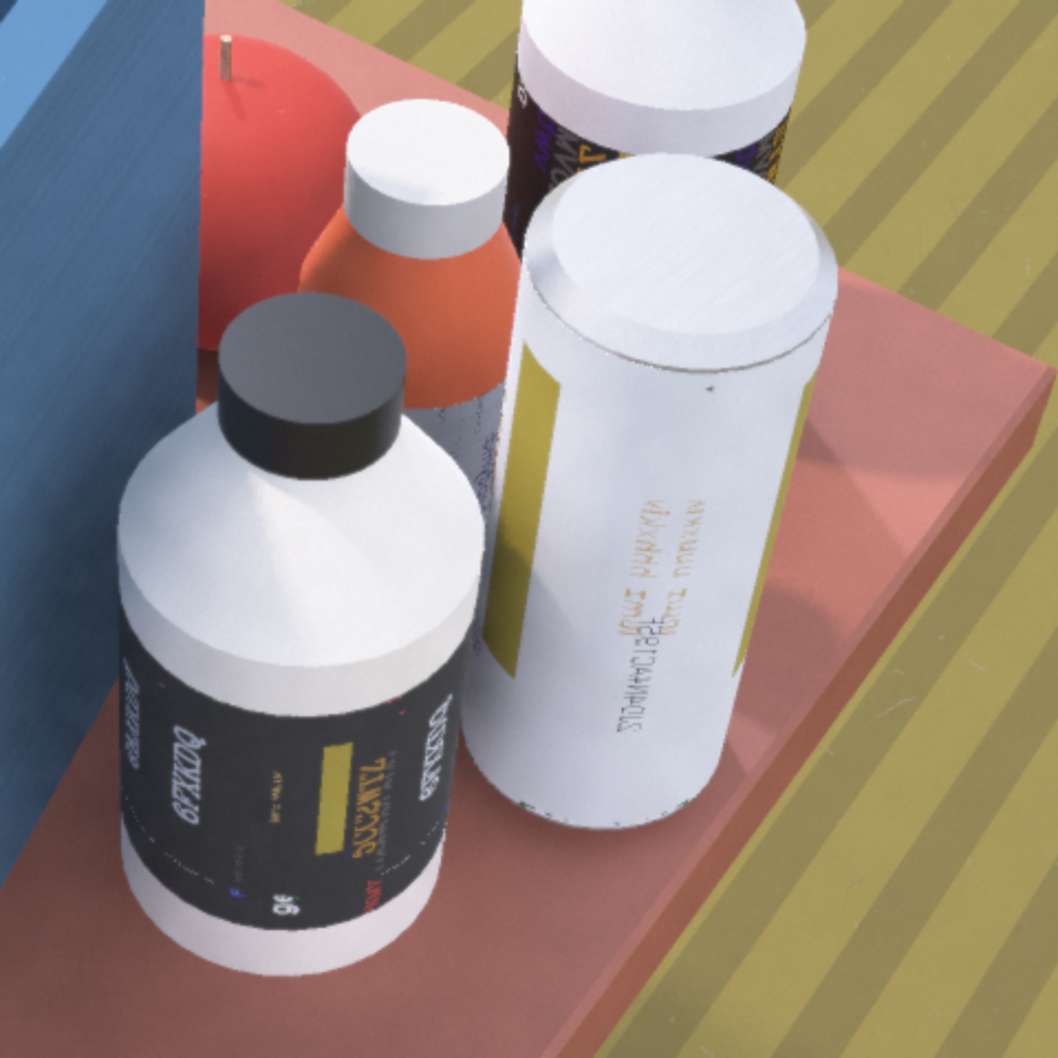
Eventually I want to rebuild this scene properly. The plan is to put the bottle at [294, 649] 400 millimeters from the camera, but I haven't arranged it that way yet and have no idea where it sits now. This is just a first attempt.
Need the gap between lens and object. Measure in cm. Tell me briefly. Somewhere near 44.7 cm.
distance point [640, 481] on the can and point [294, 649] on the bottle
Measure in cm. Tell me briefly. 6.6 cm
